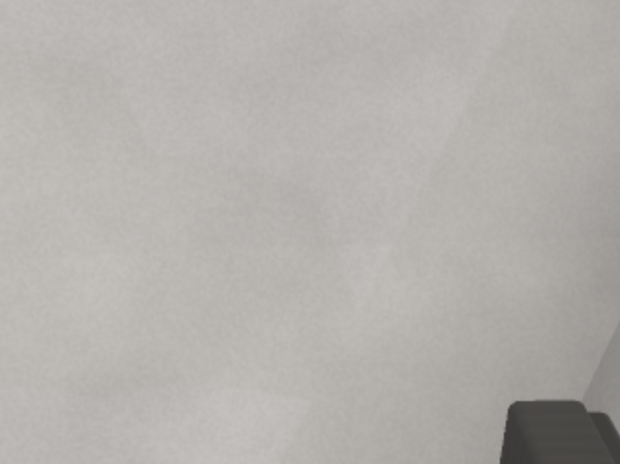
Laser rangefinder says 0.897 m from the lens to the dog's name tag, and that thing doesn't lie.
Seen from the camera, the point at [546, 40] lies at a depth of 0.177 m.
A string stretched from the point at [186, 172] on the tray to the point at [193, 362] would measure 0.03 m.
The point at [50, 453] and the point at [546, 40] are 0.107 m apart.
